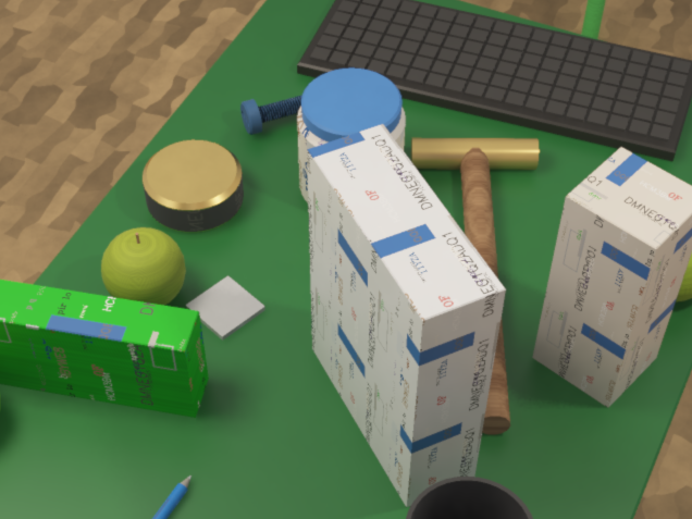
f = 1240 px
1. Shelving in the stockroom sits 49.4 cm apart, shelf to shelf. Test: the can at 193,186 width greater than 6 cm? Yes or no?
Yes
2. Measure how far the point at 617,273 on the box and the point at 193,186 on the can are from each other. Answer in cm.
38 cm
